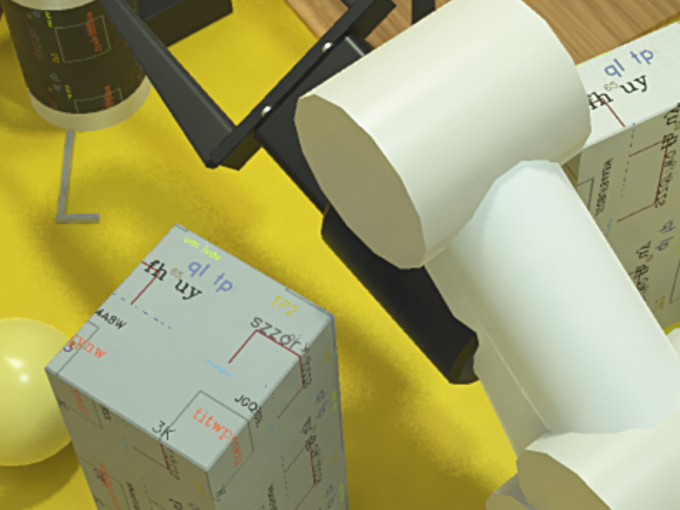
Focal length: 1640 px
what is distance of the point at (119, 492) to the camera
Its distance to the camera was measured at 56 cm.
56 cm.
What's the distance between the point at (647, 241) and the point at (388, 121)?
Approx. 21 cm.
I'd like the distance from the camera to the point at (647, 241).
Approx. 63.5 cm.
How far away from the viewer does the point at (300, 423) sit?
Approx. 53.7 cm.
